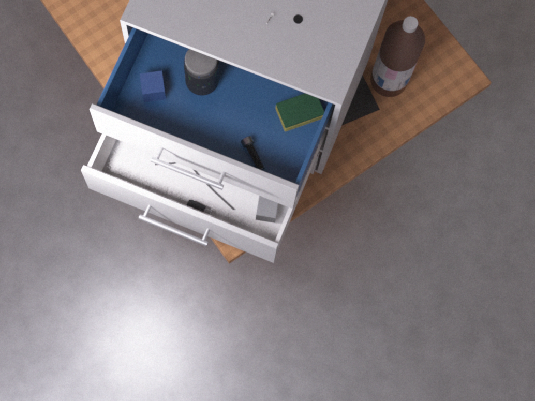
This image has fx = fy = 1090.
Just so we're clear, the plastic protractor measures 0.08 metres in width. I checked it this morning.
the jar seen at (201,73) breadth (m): 0.07
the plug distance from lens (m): 2.32
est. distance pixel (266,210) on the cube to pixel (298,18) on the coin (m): 0.41
